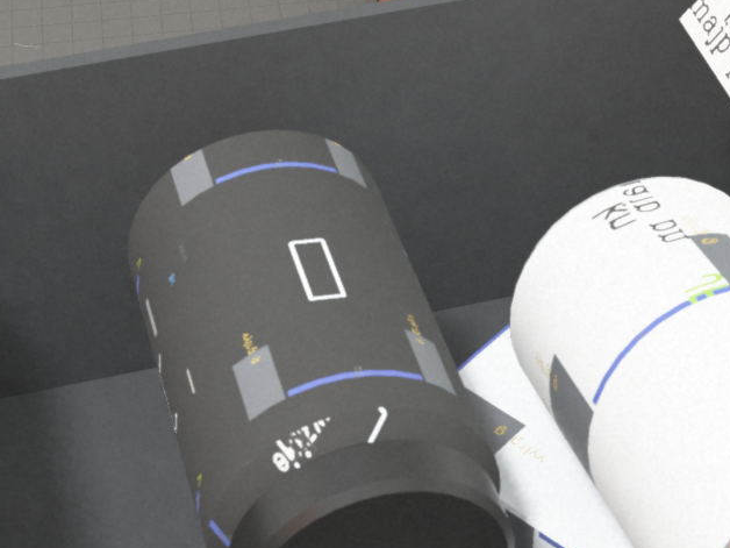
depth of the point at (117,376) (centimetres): 59
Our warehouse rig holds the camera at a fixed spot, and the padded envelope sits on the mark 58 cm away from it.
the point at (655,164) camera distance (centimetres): 59
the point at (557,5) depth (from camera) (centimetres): 54
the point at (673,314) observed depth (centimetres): 42
